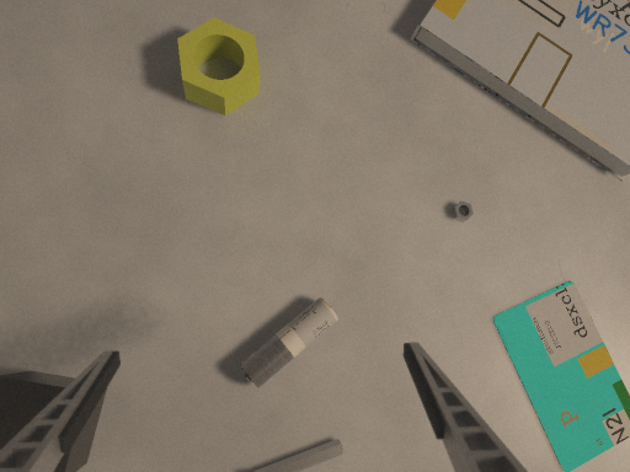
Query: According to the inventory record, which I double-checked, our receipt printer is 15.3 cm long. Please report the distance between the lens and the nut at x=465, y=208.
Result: Roughly 27.2 cm
